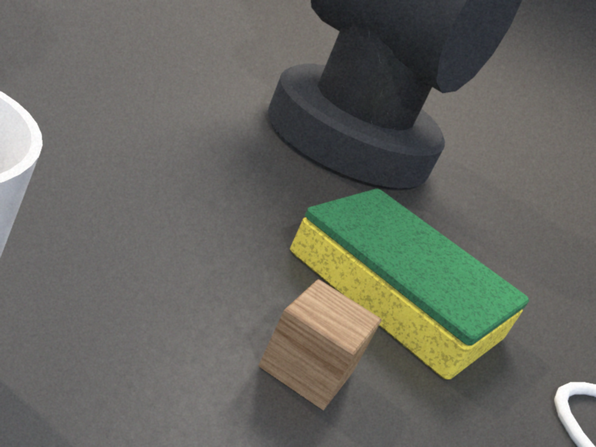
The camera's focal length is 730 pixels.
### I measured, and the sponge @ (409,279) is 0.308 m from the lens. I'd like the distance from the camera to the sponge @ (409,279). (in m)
0.308 m.

